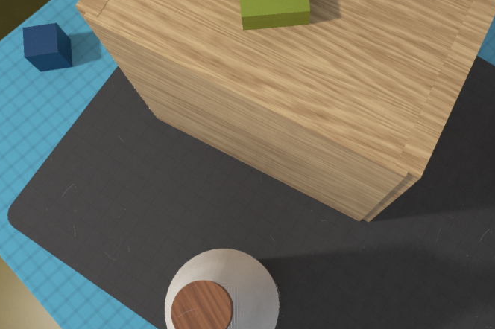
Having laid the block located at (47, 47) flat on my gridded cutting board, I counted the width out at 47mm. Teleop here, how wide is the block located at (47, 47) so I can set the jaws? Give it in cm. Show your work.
Physical span = 4.7 cm, as given
Answer: 4.7 cm
